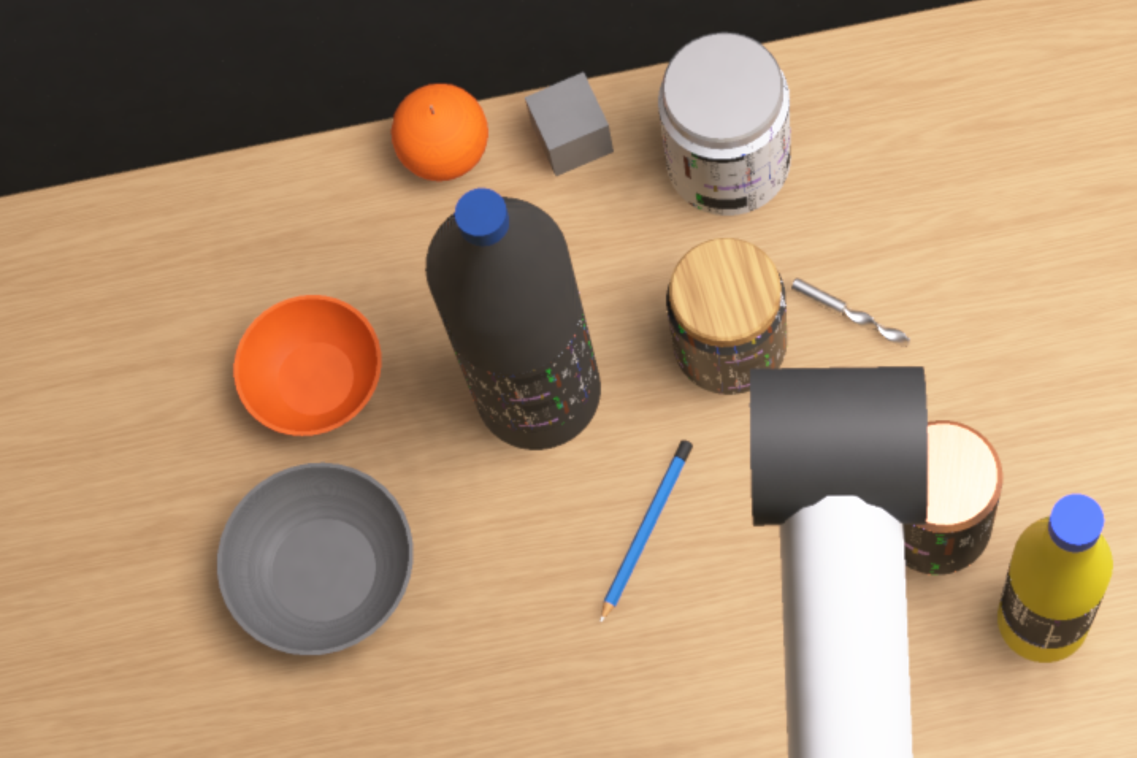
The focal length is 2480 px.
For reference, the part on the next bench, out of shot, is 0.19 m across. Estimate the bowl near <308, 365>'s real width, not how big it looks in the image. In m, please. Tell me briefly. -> Around 0.1 m, I'd say.
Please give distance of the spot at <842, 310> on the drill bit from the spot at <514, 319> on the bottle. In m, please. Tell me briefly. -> Around 0.32 m, point to point.
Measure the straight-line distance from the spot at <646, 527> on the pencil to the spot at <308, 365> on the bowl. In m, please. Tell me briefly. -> Around 0.27 m, point to point.
